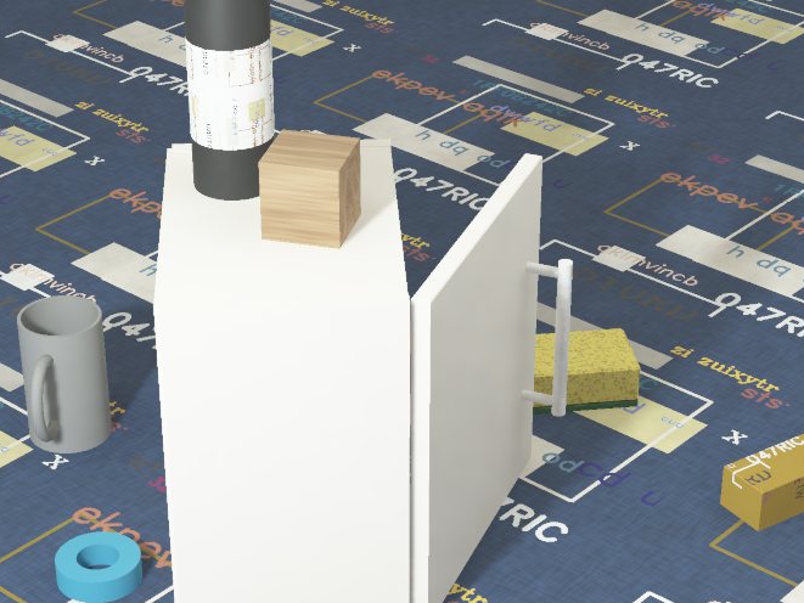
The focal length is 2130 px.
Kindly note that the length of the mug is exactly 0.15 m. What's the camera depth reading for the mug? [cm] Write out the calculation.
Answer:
Physical size = 15.0 cm, as given
Edges: (57, 295), (72, 453)
Apparent size = sqrt((72 - 57)^2 + (453 - 295)^2) = 159 px
Depth = focal length * physical size / apparent size = 2130 * 15.0 / 159 = 200.9 cm
